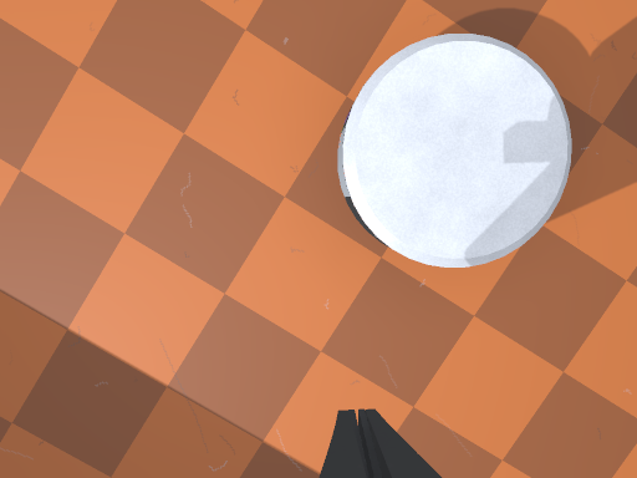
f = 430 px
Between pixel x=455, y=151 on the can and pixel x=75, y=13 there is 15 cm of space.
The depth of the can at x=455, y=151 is 14 cm.
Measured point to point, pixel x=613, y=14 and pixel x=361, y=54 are 10 cm apart.
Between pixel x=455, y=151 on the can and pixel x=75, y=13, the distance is 15 cm.
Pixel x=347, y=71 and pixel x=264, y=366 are 12 cm apart.
